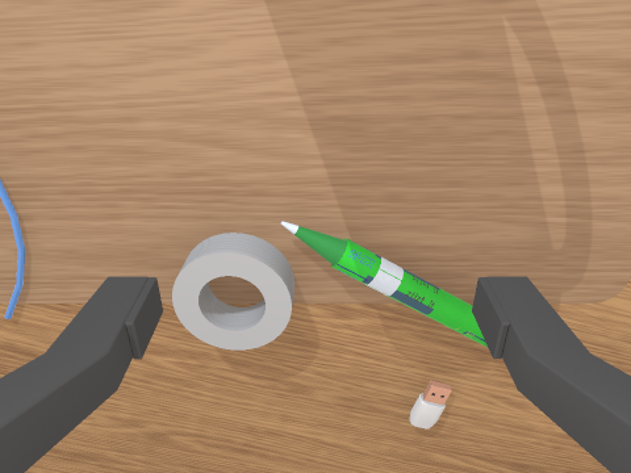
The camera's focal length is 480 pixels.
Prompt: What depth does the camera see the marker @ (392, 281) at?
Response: about 22.4 cm

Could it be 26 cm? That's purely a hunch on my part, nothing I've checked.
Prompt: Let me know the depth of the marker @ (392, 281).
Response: about 22.4 cm

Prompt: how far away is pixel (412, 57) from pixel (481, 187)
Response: about 6.6 cm

